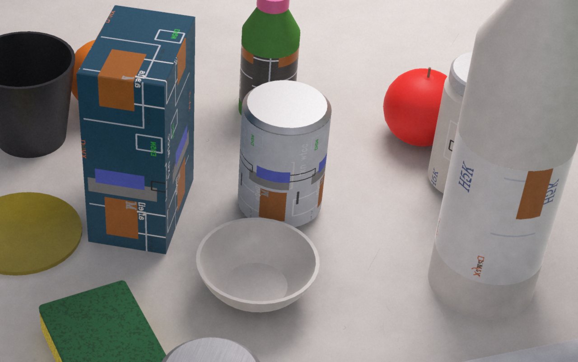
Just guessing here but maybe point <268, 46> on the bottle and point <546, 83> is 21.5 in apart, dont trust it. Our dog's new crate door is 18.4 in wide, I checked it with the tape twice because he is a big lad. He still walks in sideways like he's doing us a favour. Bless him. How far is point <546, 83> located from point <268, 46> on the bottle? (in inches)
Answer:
It's about 13.1 in.
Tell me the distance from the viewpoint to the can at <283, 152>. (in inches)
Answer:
Close to 35.2 in.
